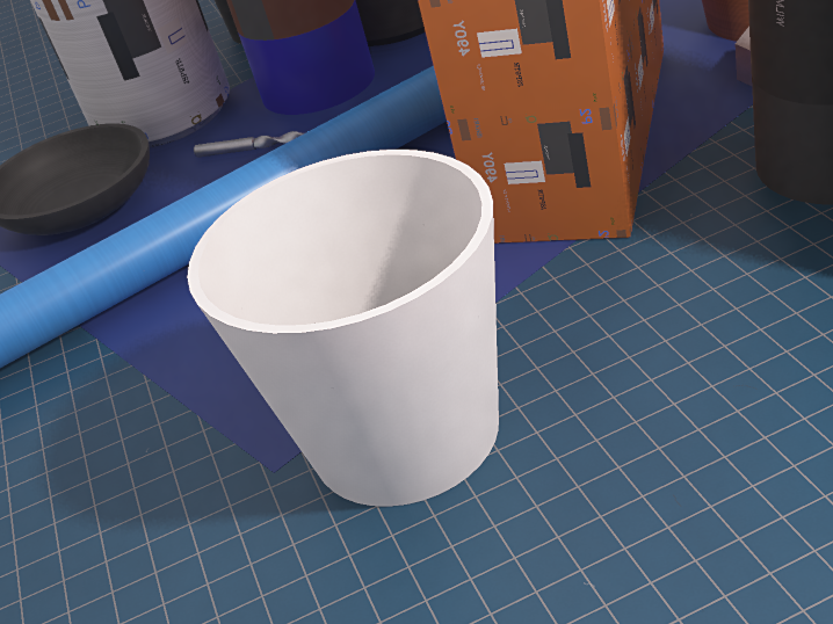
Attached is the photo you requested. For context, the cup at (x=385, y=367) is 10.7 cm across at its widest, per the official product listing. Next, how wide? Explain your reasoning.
Physical span: about 10.7 cm (your figure)
So the width is 10.7 cm.
